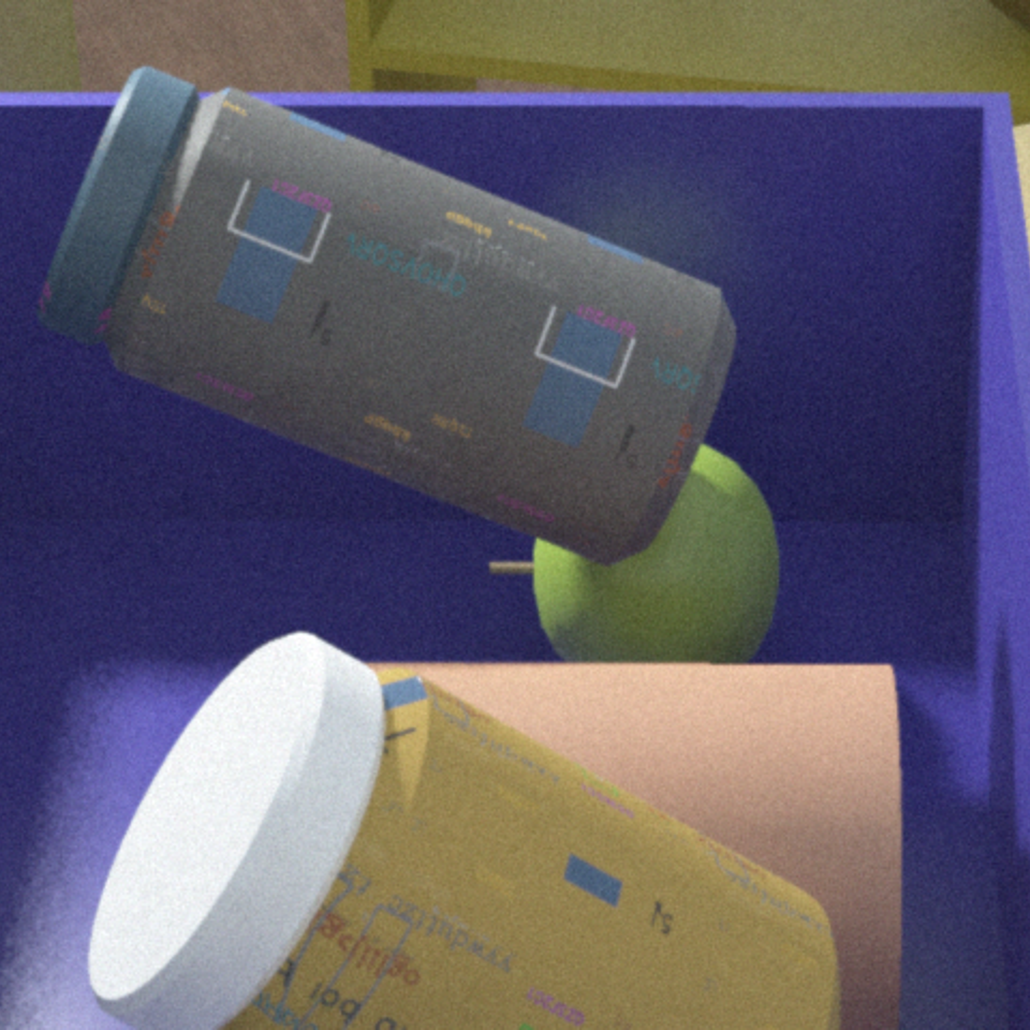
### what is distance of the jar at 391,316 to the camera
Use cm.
77.3

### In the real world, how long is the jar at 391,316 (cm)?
13.8

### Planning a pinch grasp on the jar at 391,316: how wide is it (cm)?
6.3

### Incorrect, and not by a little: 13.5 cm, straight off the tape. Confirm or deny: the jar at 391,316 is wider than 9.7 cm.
Yes.

